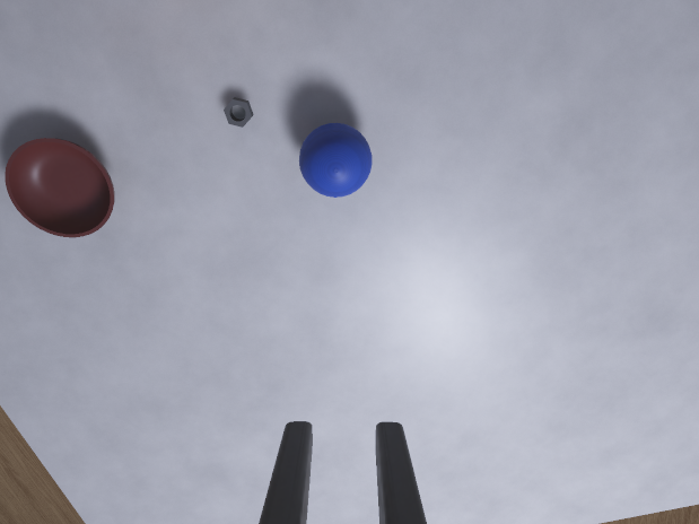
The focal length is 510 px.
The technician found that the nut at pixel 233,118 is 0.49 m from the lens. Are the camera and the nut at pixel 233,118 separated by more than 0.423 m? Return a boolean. true
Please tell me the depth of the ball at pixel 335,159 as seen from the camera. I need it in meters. about 0.451 m
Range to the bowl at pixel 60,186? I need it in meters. about 0.517 m
